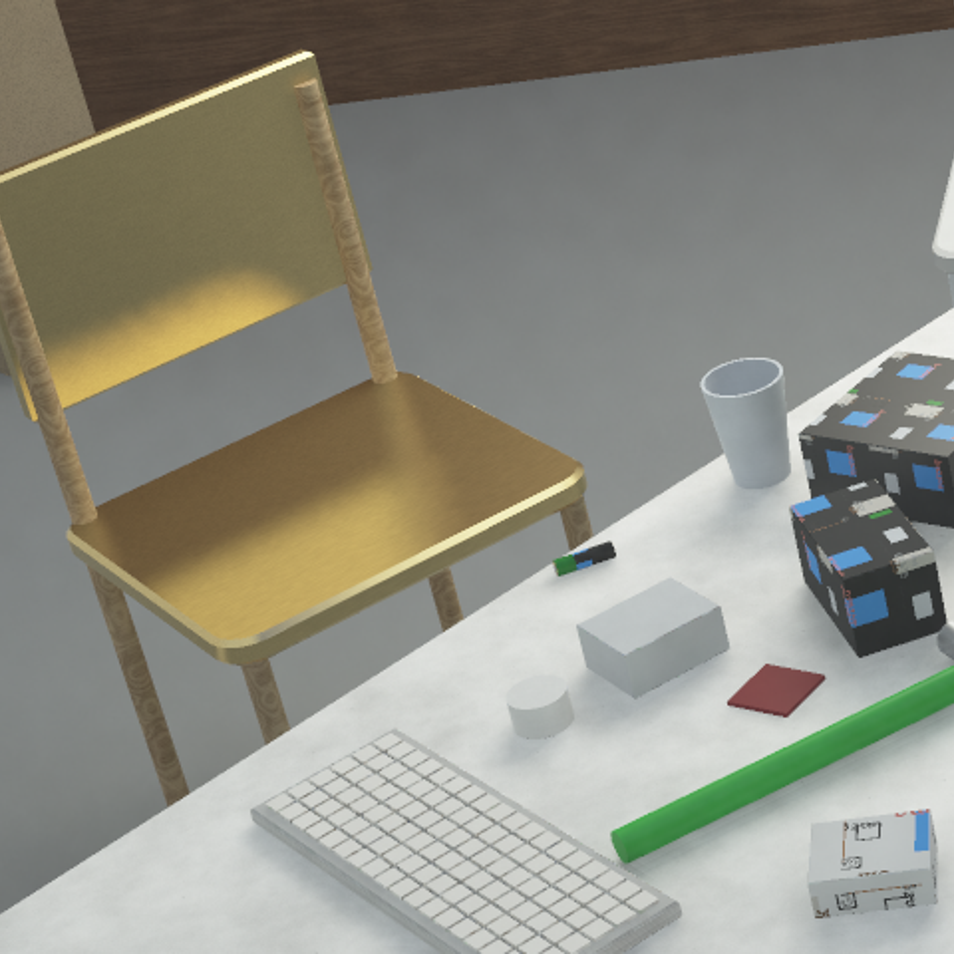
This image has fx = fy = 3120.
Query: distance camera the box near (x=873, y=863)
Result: 205 cm
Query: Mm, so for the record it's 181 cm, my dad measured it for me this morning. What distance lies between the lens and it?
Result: 181 cm
